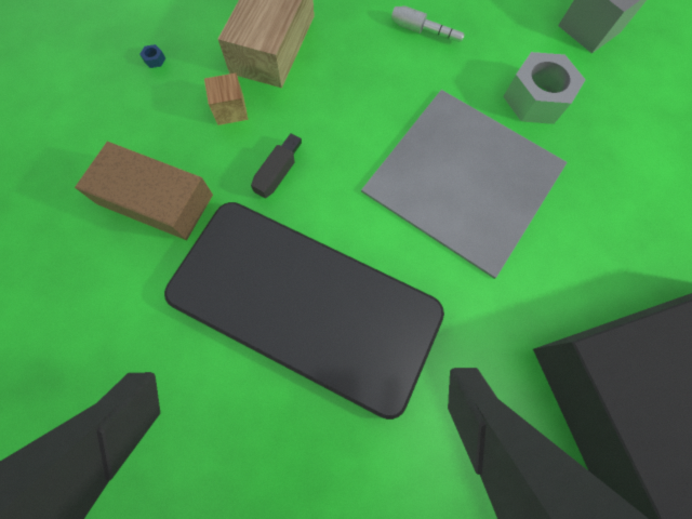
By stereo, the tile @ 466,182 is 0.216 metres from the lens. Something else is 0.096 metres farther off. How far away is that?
0.312 metres

